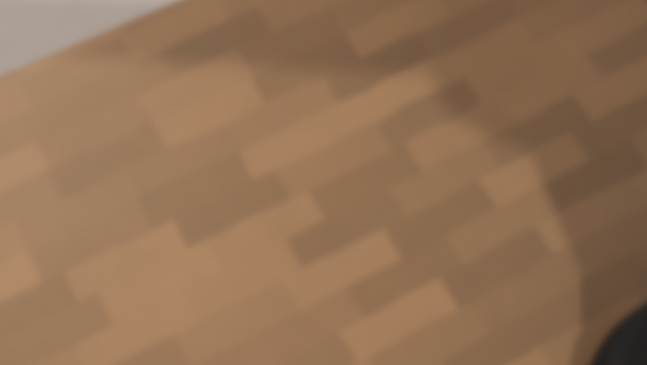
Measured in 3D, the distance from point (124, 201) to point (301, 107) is 9.5cm.
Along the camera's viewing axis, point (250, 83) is 48.8cm out.
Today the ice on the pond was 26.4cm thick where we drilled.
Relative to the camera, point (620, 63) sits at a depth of 51.6cm.
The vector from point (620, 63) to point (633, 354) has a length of 15.9cm.
